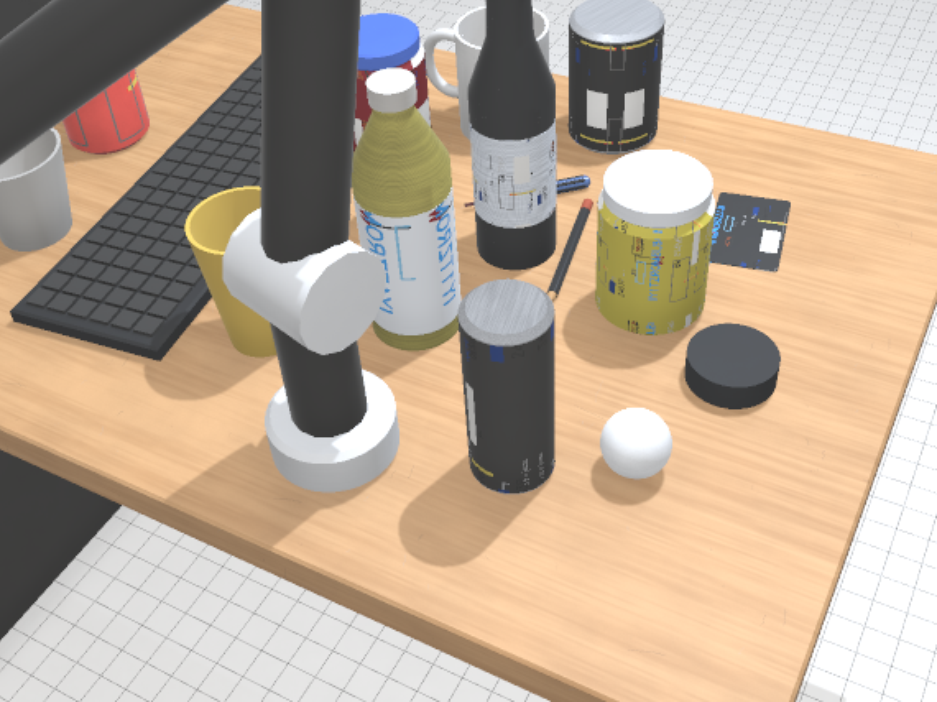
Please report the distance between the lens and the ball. 68.3 centimeters.
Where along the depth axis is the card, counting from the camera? 87.4 centimeters.
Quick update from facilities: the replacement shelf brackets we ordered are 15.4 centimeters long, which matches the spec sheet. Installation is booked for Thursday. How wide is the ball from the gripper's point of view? 4.1 centimeters.
